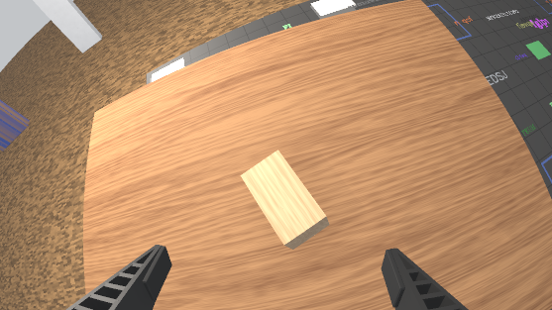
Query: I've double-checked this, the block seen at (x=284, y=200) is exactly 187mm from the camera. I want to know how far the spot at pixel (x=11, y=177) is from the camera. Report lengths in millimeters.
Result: 1373
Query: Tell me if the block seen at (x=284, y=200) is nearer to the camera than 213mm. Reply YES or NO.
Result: YES
